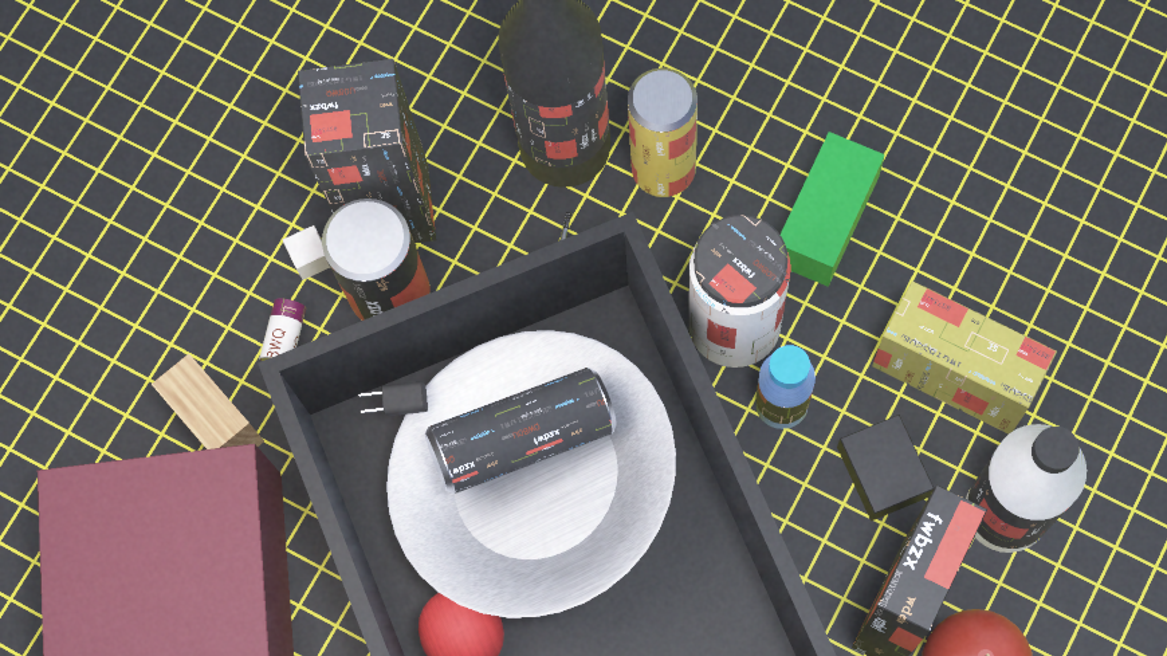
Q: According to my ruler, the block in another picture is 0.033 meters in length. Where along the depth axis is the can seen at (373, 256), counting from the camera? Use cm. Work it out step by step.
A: True size ~ 8.9 cm
Opposite edges: (351, 203), (393, 307)
Size in pixels = sqrt((393 - 351)**2 + (307 - 203)**2) = 112 px
Focal length ~ 1800 px
Depth = focal length * true size / size in pixels = 1800 * 8.9 / 112 = 143.0 cm
